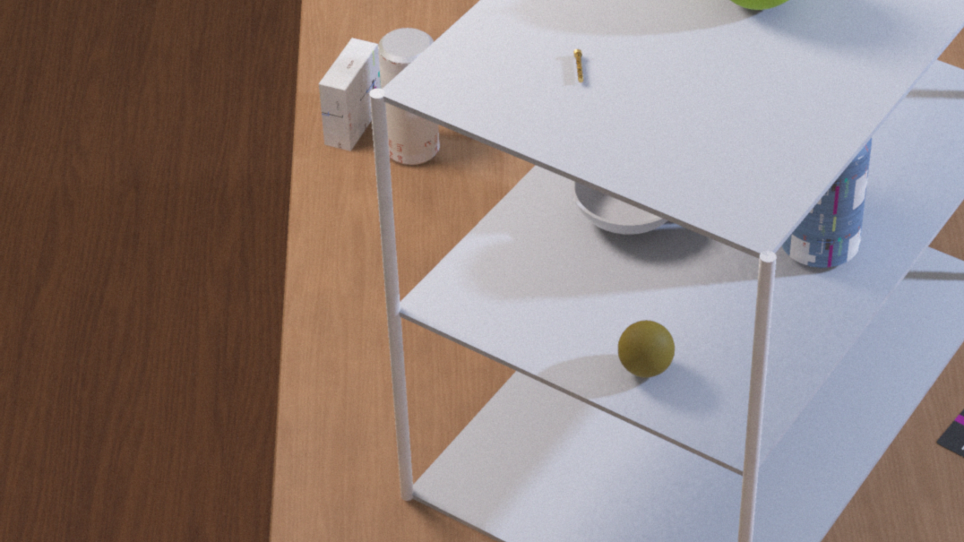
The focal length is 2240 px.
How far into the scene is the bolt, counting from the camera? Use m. 1.6 meters.
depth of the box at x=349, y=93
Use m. I'd say 2.17 meters.
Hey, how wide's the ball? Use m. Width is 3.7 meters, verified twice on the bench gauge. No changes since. About 0.04 meters, going by the photo. Is 3.7 meters a typo?
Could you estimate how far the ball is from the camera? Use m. Approximately 1.65 meters.
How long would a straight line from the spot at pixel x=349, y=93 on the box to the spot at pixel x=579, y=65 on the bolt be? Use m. Around 0.61 meters.
